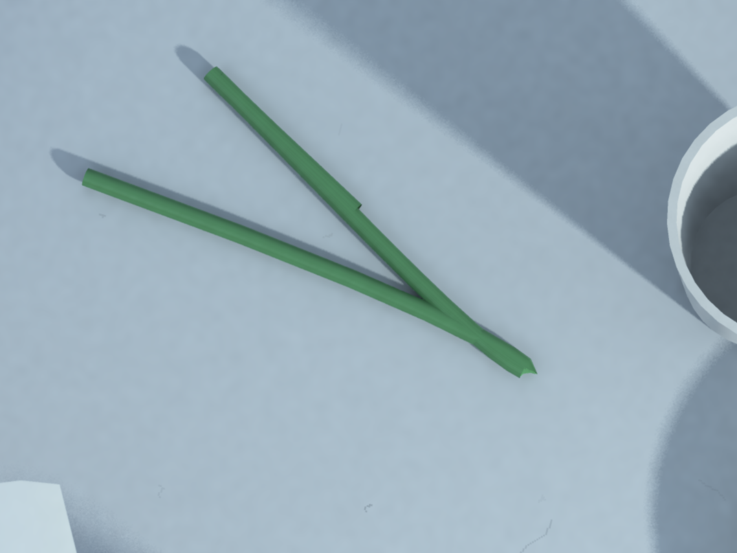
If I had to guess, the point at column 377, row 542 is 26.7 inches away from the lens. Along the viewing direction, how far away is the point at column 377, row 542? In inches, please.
44.8 inches

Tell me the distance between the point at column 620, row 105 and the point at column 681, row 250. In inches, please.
4.4 inches

